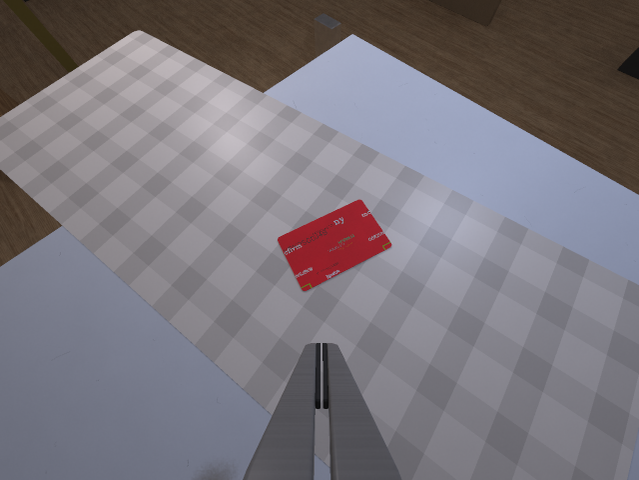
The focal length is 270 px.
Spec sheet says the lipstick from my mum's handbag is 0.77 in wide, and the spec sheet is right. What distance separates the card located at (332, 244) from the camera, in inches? 9.1 in
